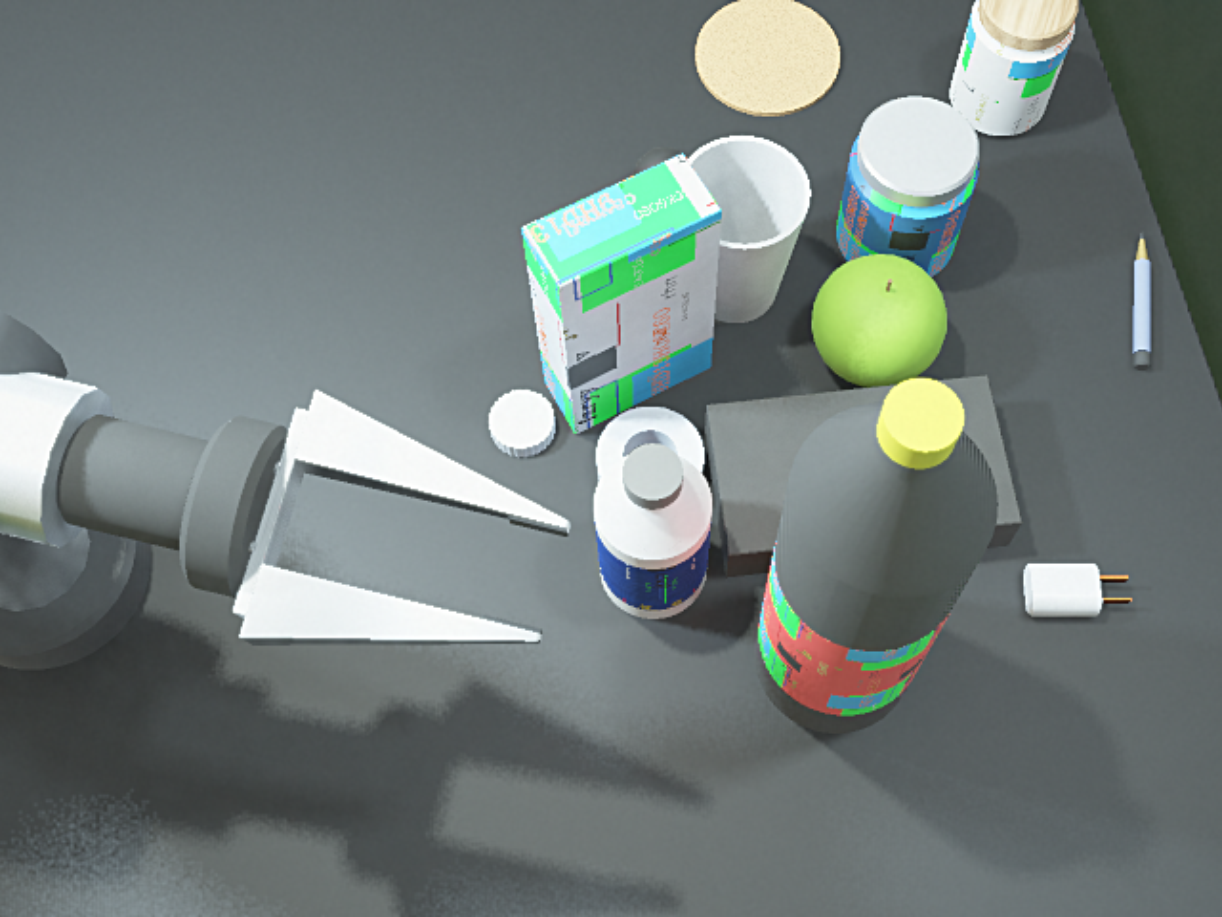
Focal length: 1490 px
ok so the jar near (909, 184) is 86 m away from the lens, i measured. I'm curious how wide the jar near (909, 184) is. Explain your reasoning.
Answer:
86 m can't be right, so I'll go by the picture.
Depth ≈ 86.4 cm
Opposite edges: (849, 171), (971, 195)
Size in pixels = √((971 − 849)² + (195 − 171)²) = 124 px
Real size = depth × size in pixels ÷ focal length = 86.4 × 124 ÷ 1490 = 7.2 cm
